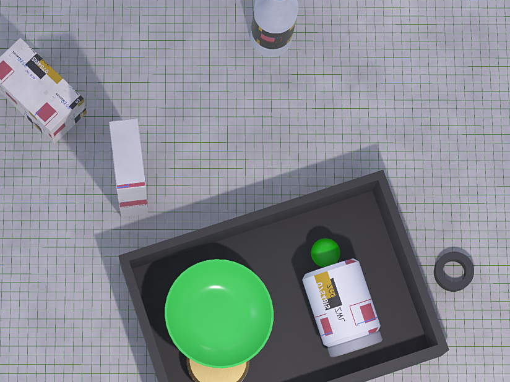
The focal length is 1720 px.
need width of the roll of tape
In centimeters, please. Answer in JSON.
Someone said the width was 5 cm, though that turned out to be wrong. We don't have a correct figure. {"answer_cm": 6}
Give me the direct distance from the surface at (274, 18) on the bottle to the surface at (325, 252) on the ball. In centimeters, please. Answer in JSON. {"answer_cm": 33}
